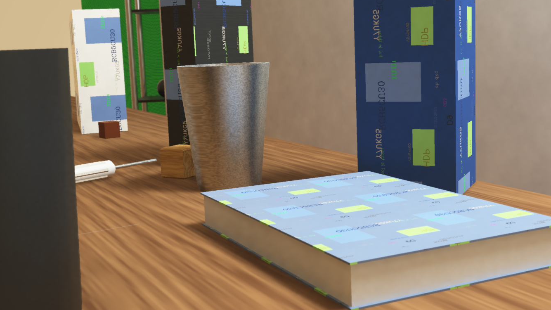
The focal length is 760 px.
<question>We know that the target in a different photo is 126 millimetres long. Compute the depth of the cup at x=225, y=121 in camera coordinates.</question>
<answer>573 millimetres.</answer>
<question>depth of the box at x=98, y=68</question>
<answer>1027 millimetres.</answer>
